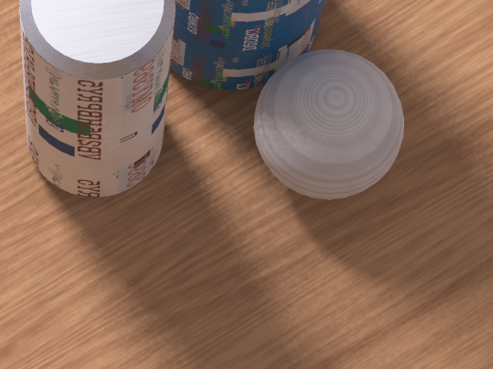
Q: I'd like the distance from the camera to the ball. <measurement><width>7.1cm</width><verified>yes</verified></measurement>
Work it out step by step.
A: Physical size ≈ 7.1 cm (from the question)
Edge pixels: (254, 124), (403, 124)
Size in the image = 403 - 254 = 149 px
Focal length ≈ 2450 px
Distance = focal length × physical size / size in the image = 2450 × 7.1 / 149 = 116.7 cm
